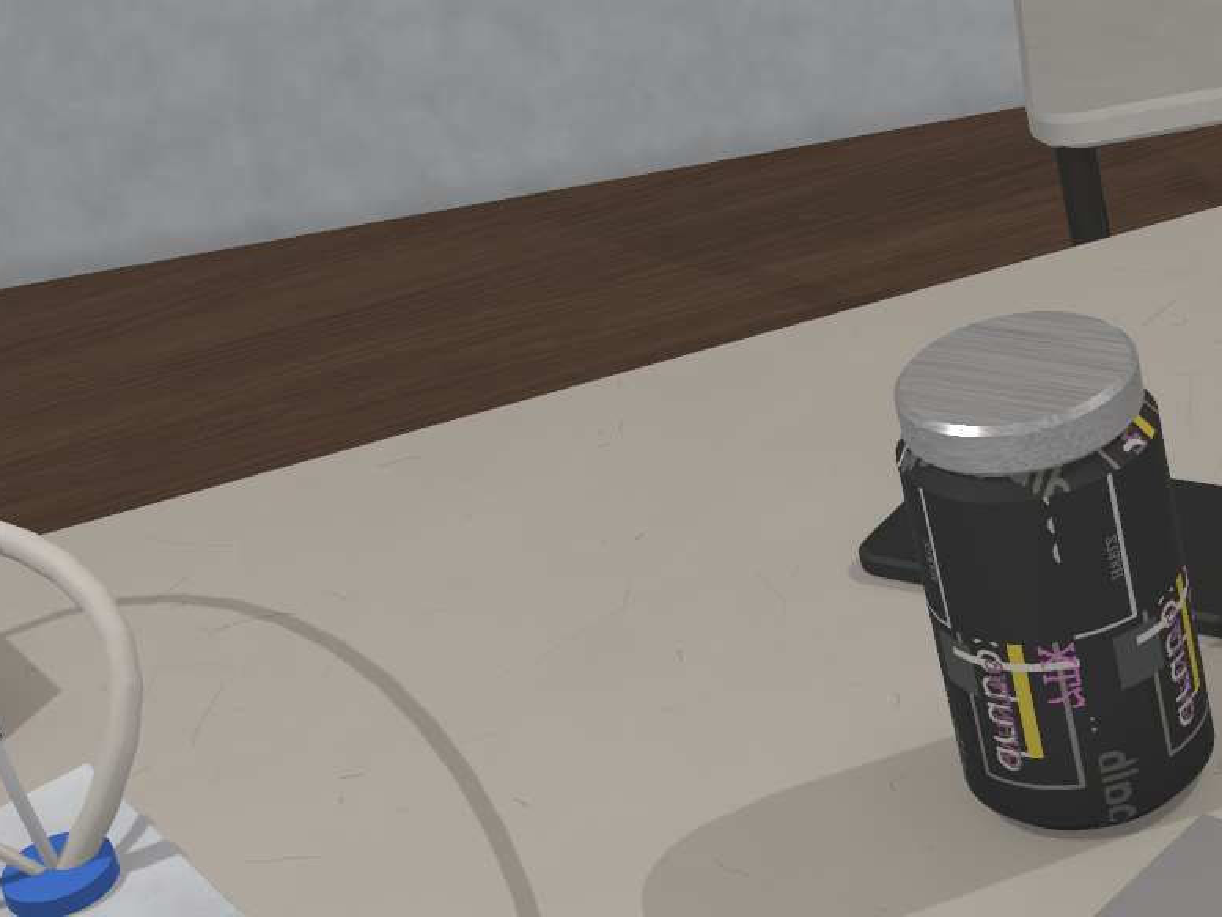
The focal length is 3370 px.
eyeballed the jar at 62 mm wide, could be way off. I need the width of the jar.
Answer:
About 69 mm
